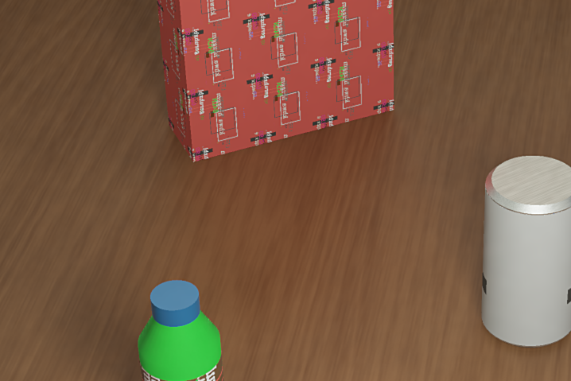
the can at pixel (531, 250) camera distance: 116.3 cm
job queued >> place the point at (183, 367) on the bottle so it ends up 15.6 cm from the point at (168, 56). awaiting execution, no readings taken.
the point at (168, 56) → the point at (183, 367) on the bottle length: 38.6 cm
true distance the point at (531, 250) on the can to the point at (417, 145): 28 cm
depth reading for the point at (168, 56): 140.9 cm
